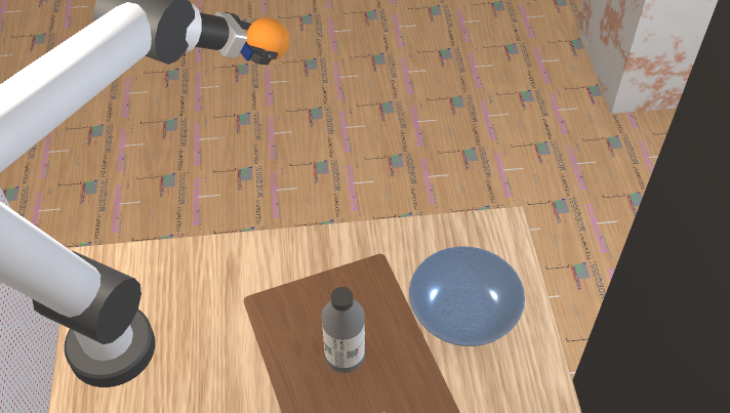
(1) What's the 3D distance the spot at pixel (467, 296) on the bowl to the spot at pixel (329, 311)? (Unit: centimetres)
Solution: 26.3
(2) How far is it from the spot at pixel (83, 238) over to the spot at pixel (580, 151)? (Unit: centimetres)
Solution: 137.5
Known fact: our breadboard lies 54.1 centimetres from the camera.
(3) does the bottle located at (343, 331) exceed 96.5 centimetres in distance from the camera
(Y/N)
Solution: Y
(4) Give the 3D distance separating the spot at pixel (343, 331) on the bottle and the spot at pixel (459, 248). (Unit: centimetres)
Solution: 25.8
